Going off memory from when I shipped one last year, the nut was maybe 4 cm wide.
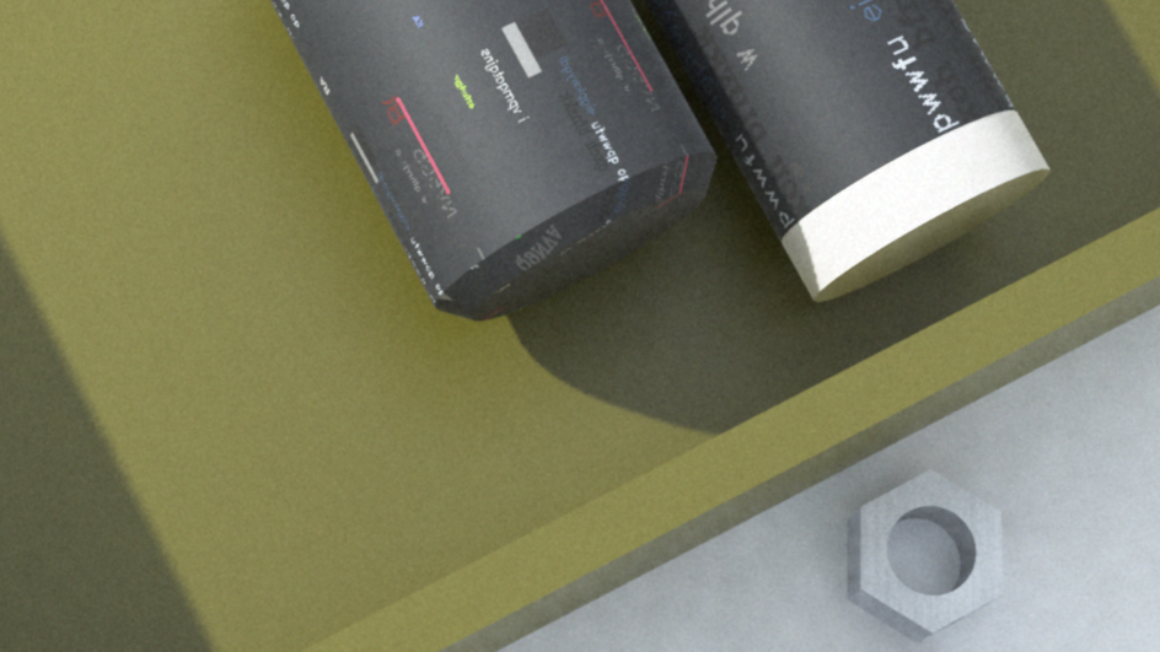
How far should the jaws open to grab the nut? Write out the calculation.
Depth ≈ 90.4 cm
Edges: (848, 597), (1000, 514)
Size in pixels = √((1000 - 848)² + (597 - 514)²) = 173 px
Focal length ≈ 4030 px
True size = depth · size in pixels / focal length = 90.4 · 173 / 4030 = 3.9 cm
